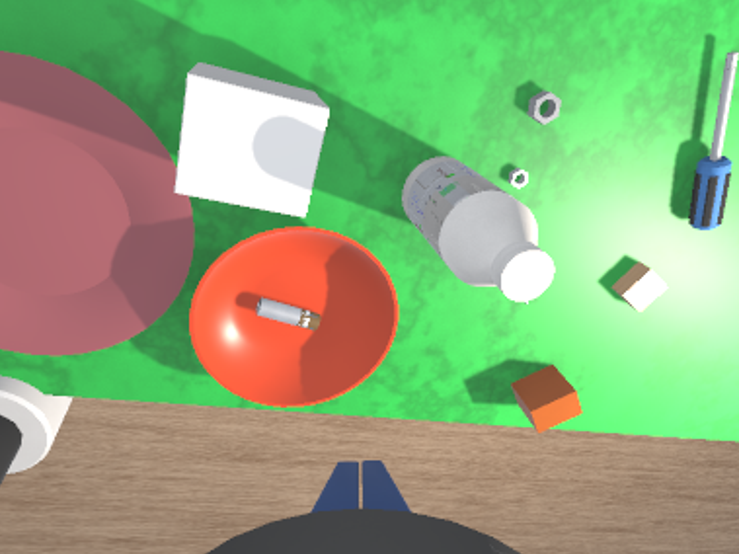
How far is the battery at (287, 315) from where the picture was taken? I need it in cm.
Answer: 40.6 centimetres.
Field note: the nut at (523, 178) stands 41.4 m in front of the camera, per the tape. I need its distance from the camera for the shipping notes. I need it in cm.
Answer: That 41.4 m doesn't fit this picture. I'd estimate 41.4 centimetres.
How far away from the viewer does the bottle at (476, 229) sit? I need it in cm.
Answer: 29.8 centimetres.
